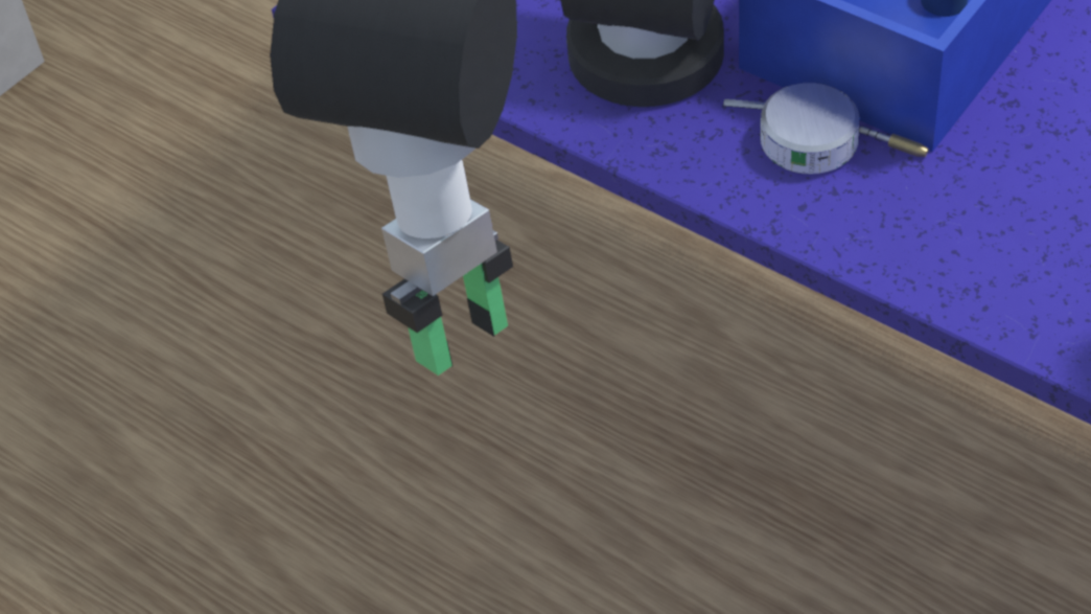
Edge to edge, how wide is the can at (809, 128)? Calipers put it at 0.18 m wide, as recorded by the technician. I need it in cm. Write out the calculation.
True size = 18.0 cm, as given
Answer: 18.0 cm
